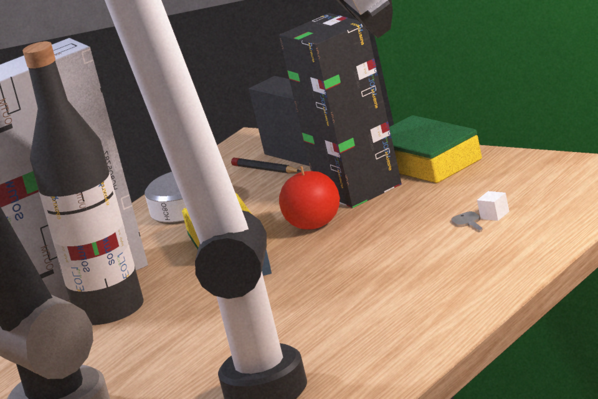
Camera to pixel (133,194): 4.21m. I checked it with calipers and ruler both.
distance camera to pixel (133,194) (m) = 4.21
